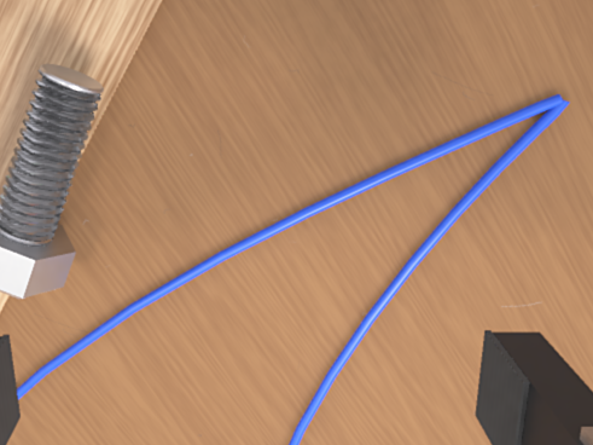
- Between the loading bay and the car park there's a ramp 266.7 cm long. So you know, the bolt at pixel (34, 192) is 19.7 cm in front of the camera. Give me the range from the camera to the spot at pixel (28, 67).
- 20.7 cm
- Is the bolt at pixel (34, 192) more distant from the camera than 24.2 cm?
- no
